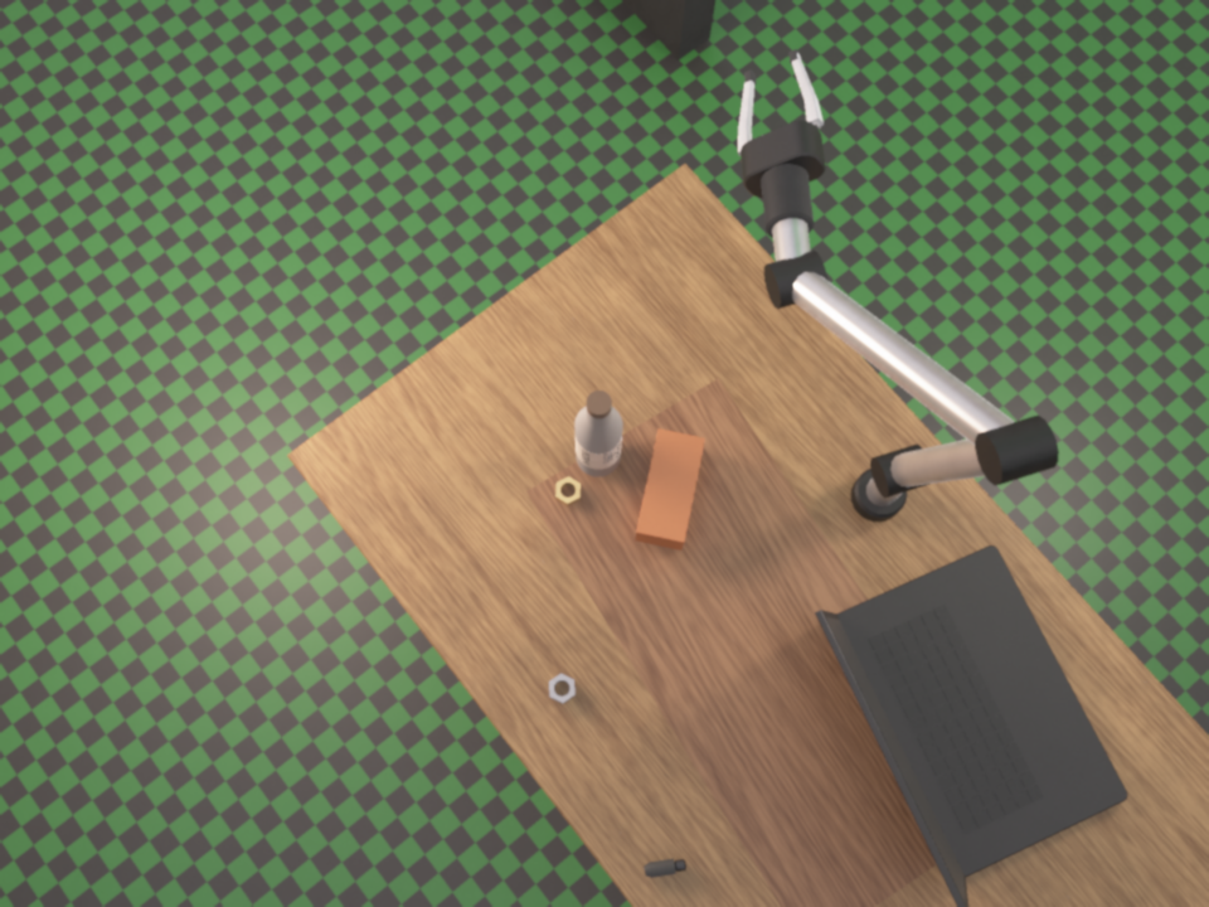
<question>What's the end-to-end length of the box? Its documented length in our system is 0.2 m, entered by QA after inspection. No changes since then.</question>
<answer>0.2 m</answer>
